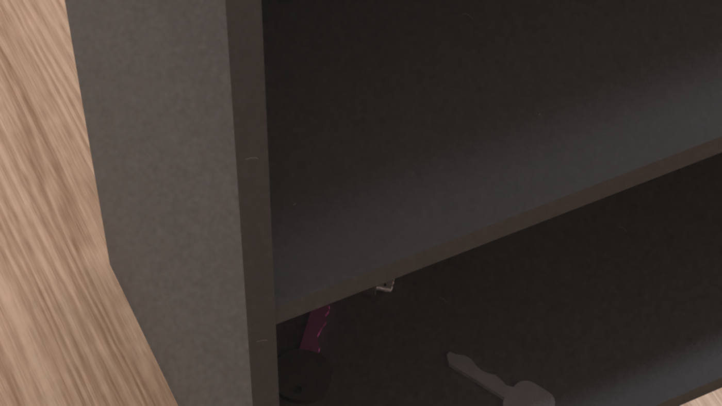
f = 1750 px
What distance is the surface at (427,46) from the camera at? Around 61.7cm
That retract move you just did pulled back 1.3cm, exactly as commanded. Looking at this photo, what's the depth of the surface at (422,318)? Around 76.2cm
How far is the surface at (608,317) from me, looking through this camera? Around 76.4cm
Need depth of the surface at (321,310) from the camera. Around 76cm
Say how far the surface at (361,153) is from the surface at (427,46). Around 5.5cm
